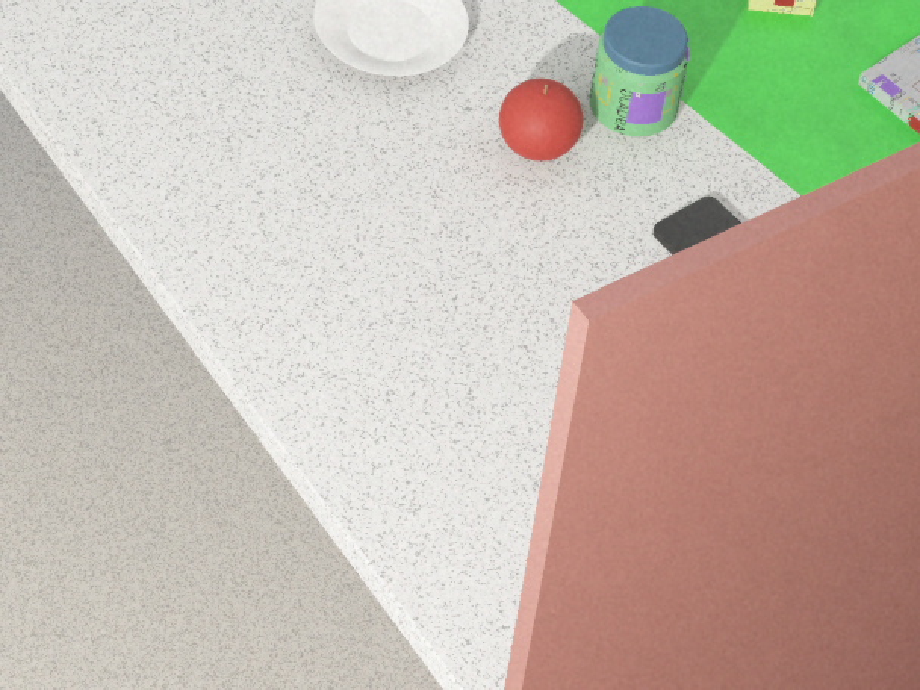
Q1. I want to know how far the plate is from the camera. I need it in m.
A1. Approximately 3.24m

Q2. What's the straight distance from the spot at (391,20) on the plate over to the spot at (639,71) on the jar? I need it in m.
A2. Approximately 0.27m

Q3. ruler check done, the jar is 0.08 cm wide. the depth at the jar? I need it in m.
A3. Approximately 3.12m

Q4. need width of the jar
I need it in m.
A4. That 0.08 cm doesn't fit this picture. I'd estimate 0.08m.

